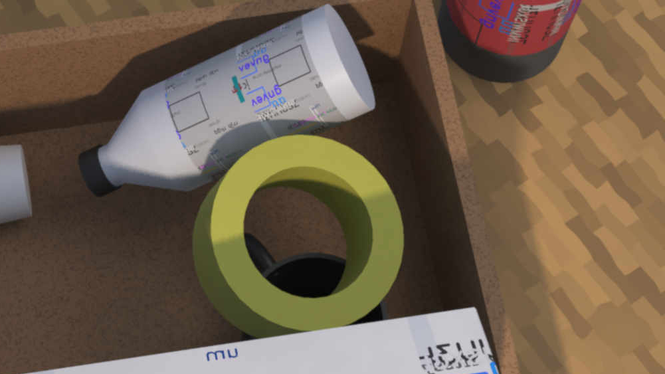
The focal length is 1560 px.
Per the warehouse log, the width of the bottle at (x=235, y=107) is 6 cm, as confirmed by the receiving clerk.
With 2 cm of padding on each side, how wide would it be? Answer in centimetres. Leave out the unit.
10

